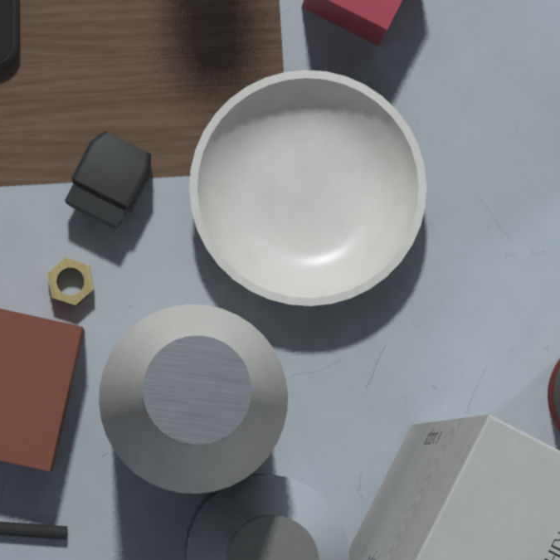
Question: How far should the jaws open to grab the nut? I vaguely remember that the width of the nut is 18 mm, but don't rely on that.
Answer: That'd be about 16 mm.

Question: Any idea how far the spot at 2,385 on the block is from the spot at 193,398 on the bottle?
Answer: Around 217 mm, point to point.

